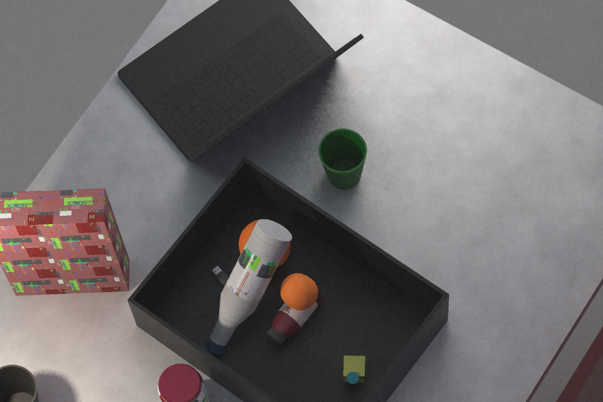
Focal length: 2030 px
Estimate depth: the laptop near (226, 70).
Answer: 3.44 metres
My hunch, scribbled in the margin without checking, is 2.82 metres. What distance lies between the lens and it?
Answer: 3.44 metres
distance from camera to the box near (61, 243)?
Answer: 3.1 metres
